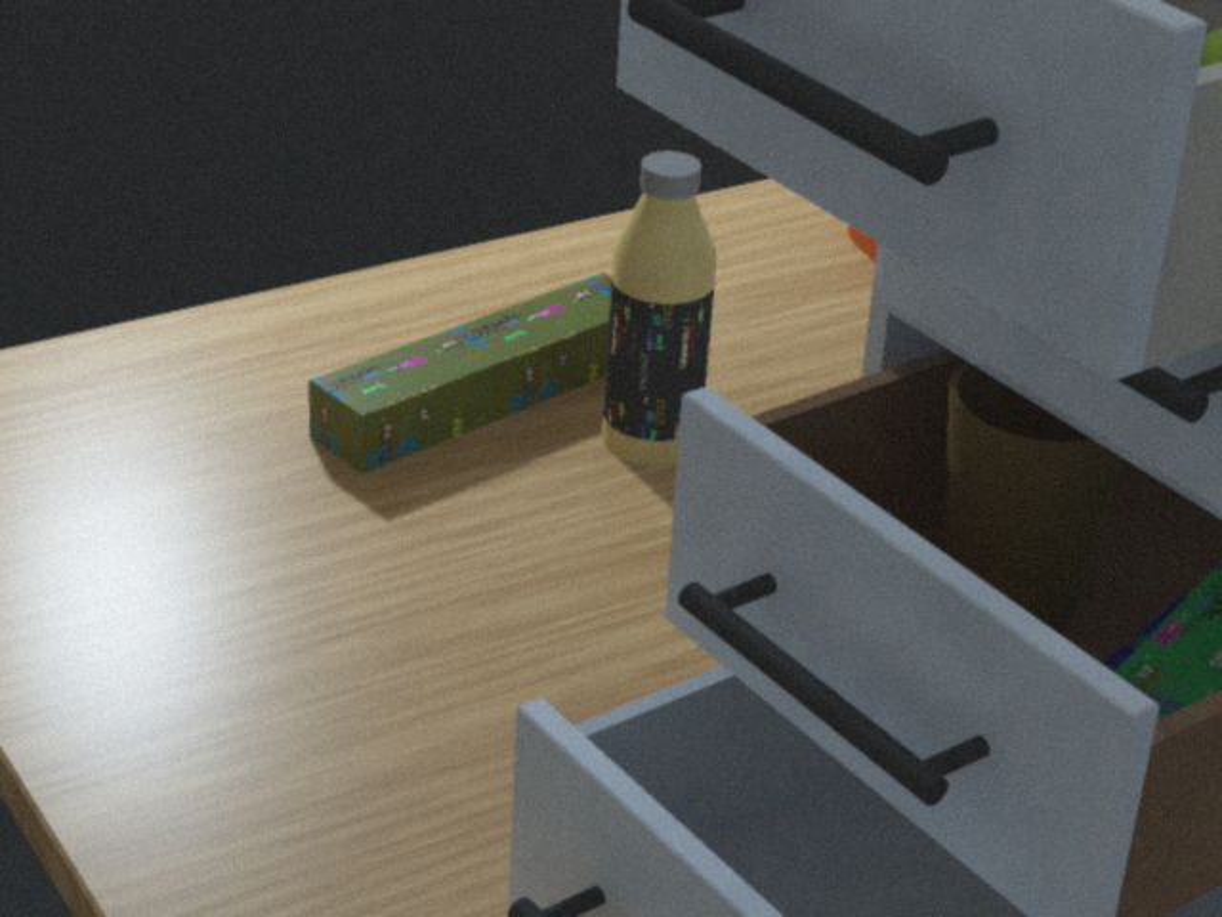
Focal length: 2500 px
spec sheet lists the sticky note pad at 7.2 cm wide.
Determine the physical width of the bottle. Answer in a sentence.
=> The physical width of the bottle comes out to 5.4 cm.
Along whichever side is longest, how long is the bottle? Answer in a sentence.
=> The true length of the bottle, not its pixel size, is 16.9 cm.
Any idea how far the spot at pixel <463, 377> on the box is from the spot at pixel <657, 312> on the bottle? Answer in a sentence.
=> Between the spot at pixel <463, 377> on the box and the spot at pixel <657, 312> on the bottle, the distance is 11.7 cm.
